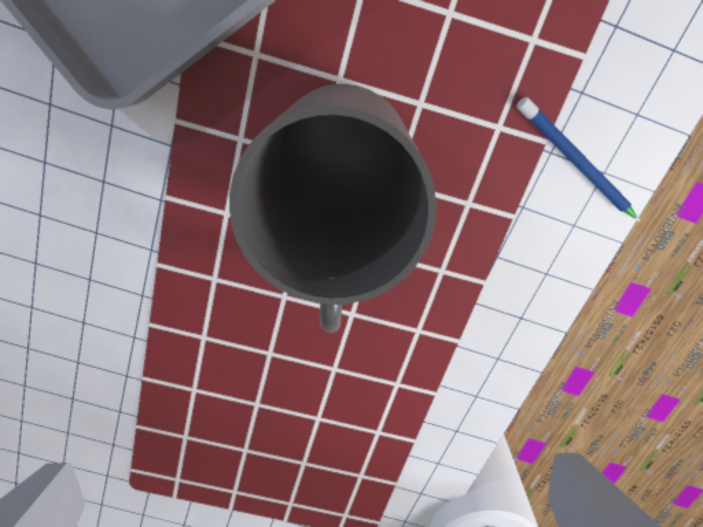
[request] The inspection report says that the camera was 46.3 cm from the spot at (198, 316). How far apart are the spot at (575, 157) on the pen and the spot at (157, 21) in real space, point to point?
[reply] 33.6 cm
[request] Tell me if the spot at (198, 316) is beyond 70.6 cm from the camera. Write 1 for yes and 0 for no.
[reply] 0
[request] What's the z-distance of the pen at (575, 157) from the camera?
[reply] 38.5 cm
